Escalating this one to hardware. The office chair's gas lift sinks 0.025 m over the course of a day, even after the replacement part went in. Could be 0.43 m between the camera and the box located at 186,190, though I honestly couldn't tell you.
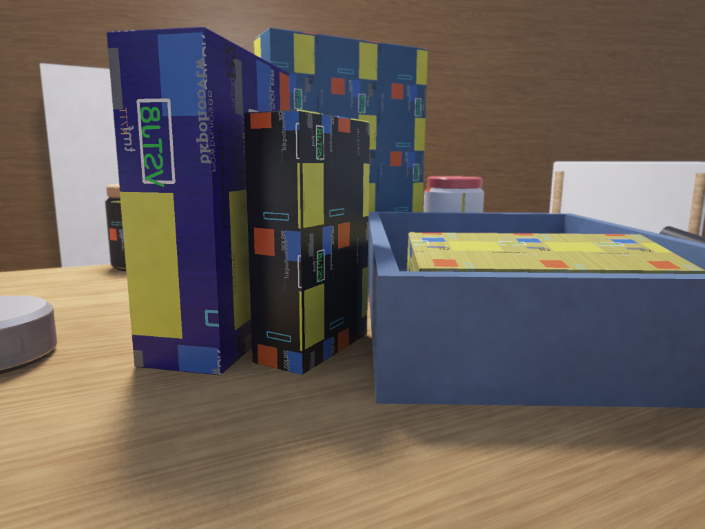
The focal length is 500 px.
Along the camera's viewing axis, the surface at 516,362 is 0.28 m out.
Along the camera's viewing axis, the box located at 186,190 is 0.3 m out.
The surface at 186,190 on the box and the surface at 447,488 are 0.22 m apart.
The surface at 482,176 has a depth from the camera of 3.67 m.
